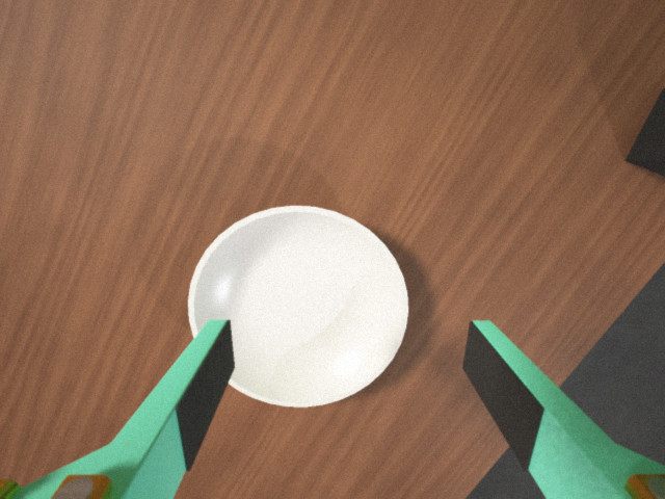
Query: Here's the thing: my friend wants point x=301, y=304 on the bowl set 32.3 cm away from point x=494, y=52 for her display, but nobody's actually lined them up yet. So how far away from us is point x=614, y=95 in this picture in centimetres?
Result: roughly 17.2 centimeters
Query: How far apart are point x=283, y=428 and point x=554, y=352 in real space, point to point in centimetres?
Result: roughly 19.1 centimeters
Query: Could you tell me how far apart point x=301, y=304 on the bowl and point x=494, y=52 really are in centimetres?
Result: roughly 17.1 centimeters
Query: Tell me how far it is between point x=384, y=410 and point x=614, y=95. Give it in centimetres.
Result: roughly 23.1 centimeters
